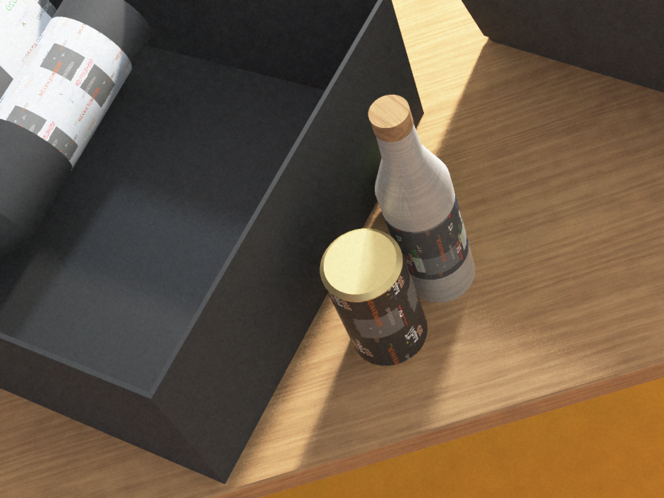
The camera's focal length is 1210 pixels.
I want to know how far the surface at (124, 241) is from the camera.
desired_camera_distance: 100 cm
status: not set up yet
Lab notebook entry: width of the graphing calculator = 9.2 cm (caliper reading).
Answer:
115.6 cm
